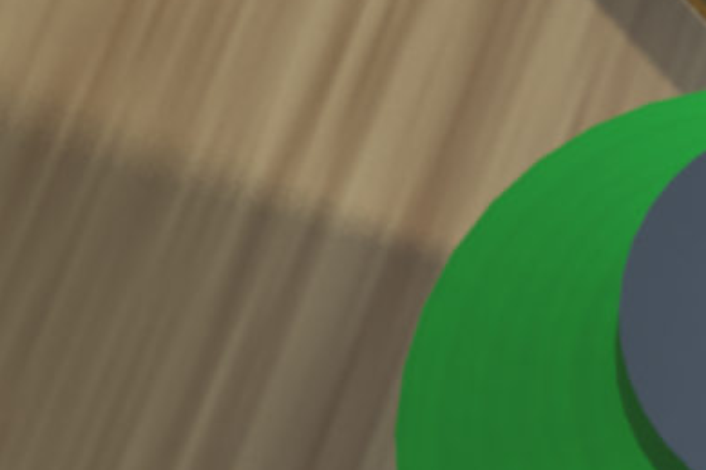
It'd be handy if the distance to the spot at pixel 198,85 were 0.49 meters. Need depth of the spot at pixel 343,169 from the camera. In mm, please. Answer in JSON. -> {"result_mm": 365}
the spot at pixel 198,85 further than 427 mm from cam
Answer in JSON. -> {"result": false}
